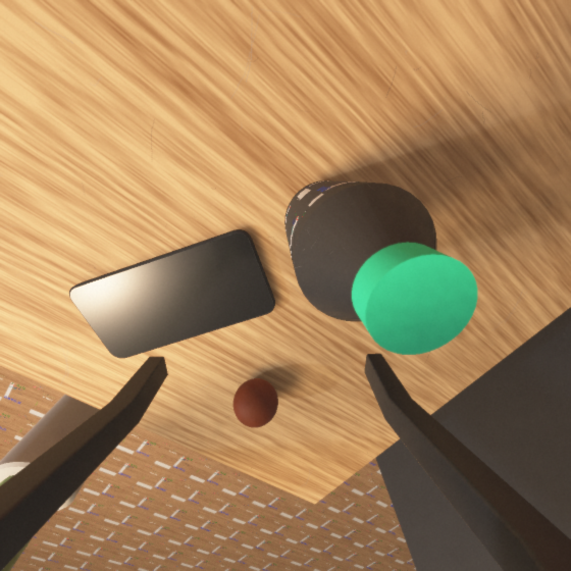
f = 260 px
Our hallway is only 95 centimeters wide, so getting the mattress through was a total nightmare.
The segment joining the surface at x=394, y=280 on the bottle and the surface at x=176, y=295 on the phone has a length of 19 centimeters.
